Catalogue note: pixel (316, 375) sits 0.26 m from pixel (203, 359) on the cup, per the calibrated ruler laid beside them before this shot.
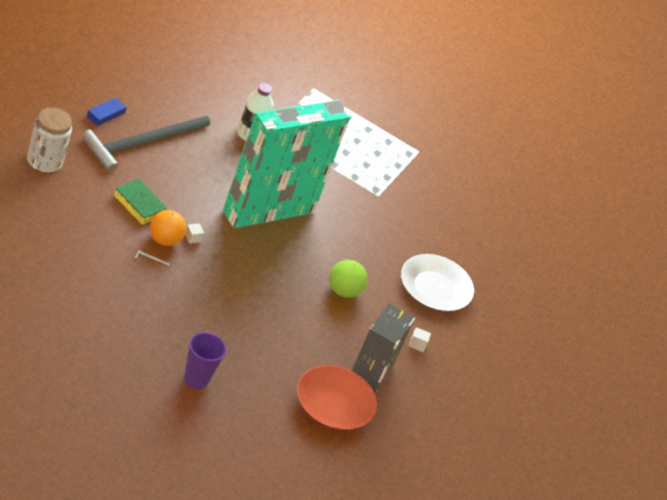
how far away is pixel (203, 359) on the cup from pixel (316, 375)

The stated value is 0.26 m.

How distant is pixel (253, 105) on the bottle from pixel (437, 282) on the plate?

It comes to 0.54 m.

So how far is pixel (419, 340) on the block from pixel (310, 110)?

Straight line: 0.5 m.

